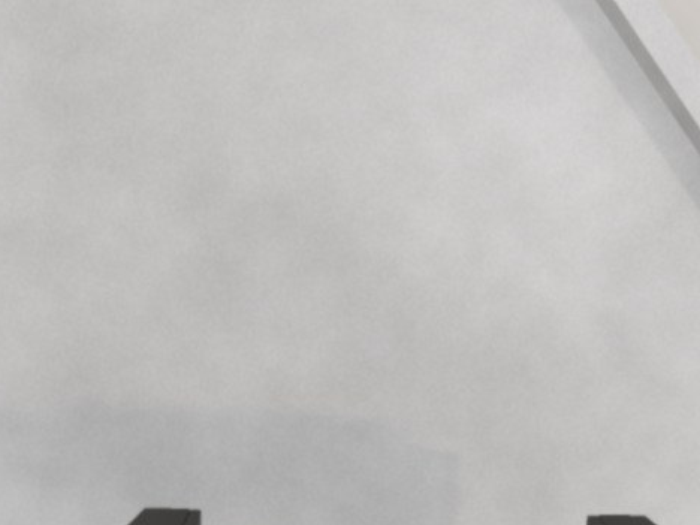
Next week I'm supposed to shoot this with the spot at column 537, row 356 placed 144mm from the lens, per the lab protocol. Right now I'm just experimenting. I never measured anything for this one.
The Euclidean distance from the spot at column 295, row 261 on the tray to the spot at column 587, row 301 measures 61mm.
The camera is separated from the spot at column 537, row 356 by 168mm.
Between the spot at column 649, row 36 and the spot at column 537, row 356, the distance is 66mm.
